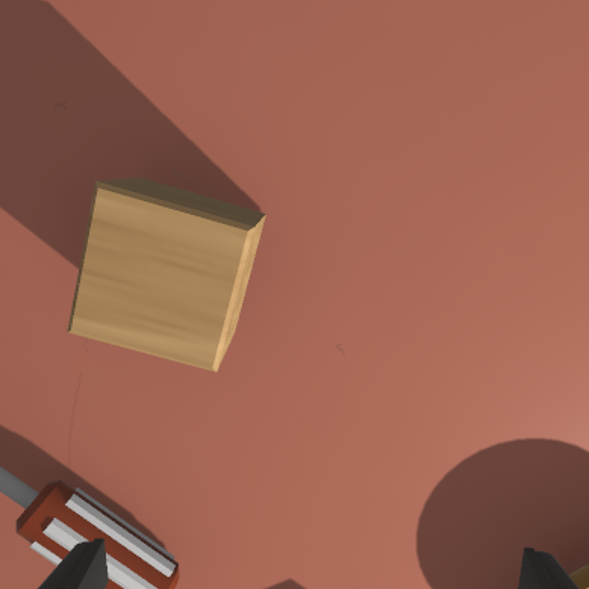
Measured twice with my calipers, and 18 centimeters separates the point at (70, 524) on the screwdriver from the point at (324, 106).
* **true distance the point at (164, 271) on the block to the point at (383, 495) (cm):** 13.4
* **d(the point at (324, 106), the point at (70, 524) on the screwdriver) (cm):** 18
